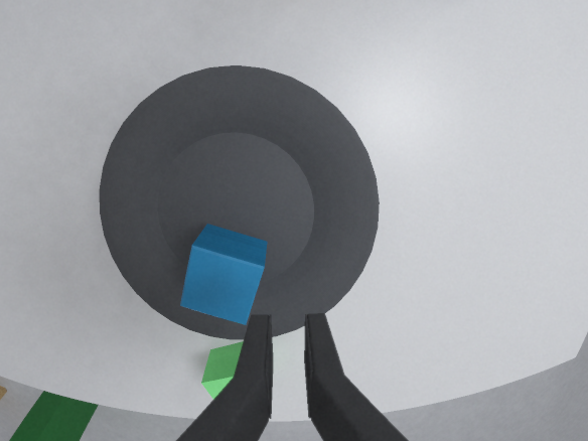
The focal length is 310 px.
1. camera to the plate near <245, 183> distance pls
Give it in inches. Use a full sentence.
Seen from the camera, the plate near <245, 183> lies at a depth of 8 inches.
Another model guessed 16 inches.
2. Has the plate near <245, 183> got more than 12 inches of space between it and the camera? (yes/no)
No
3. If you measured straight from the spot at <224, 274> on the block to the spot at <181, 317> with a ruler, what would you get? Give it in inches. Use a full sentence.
From the spot at <224, 274> on the block to the spot at <181, 317> it is 3 inches.
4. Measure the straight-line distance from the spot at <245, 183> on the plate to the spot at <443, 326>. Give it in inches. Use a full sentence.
Between the spot at <245, 183> on the plate and the spot at <443, 326>, the distance is 8 inches.
